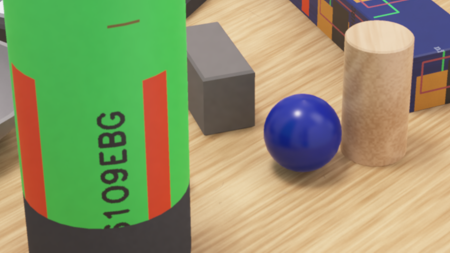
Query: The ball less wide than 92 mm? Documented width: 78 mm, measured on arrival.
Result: yes
